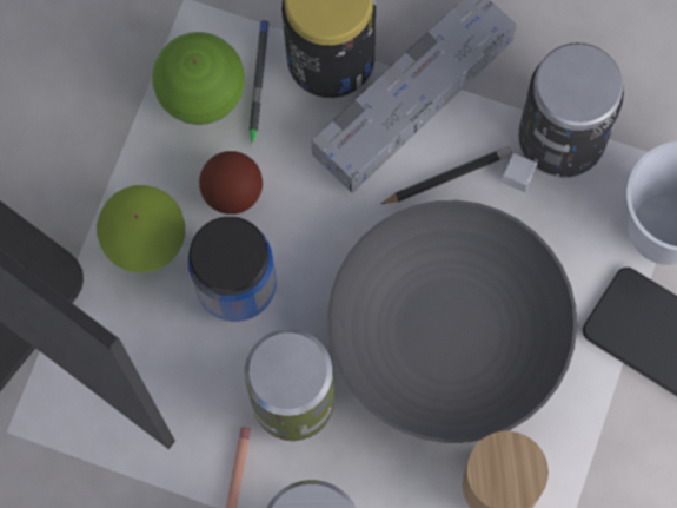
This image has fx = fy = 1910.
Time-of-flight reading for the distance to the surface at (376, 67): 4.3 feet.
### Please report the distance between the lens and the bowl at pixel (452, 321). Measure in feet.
about 4.1 feet

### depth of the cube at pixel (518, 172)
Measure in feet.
about 4.2 feet

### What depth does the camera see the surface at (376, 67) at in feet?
4.3 feet

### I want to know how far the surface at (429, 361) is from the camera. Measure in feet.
about 4.1 feet

